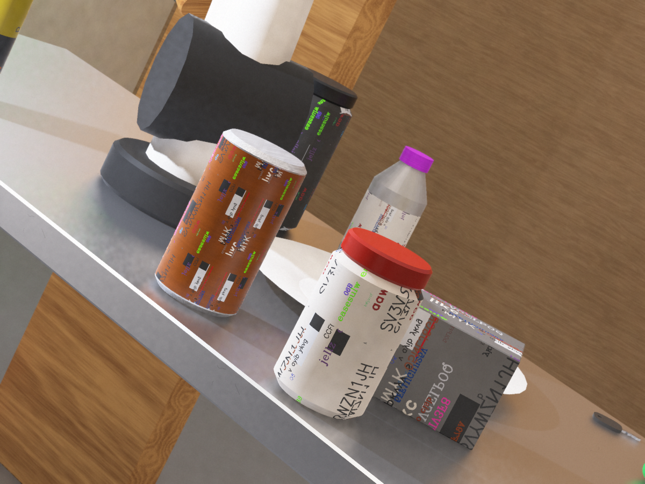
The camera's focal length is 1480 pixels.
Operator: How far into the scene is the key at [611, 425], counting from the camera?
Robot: ~1312 millimeters
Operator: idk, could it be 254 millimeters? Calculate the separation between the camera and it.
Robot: ~1312 millimeters
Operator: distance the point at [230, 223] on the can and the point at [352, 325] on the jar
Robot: ~137 millimeters
